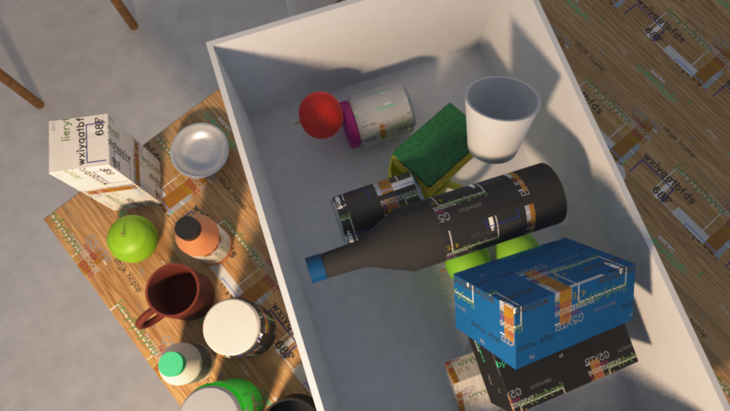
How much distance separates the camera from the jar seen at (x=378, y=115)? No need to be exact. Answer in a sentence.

It's about 82 cm away.

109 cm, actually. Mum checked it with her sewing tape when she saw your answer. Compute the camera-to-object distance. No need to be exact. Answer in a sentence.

The camera is 109 cm from the jar seen at (x=378, y=115).

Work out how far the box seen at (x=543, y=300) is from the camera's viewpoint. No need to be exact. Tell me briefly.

Depth: 74 cm.

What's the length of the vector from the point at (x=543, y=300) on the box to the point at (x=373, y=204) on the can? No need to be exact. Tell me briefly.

Straight line: 31 cm.

